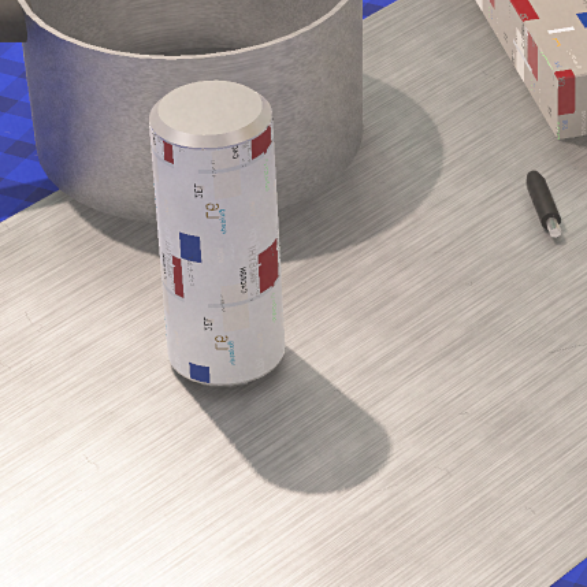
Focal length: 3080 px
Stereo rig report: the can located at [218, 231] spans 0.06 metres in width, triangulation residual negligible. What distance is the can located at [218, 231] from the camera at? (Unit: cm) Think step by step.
True size = 6.0 cm (from the question)
Endpoints: (159, 237), (278, 230)
Apparent size = √((278 - 159)² + (237 - 230)²) = 119 px
Distance from the camera = focal length · true size / apparent size = 3080 · 6.0 / 119 = 155.3 cm
